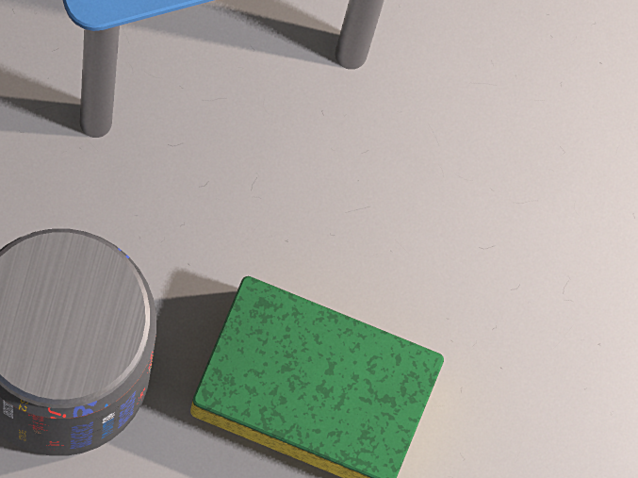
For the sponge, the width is 0.2 feet.
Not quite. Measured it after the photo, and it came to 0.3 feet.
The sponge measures 0.3 feet across.
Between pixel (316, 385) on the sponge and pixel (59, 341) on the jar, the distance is 0.7 feet.
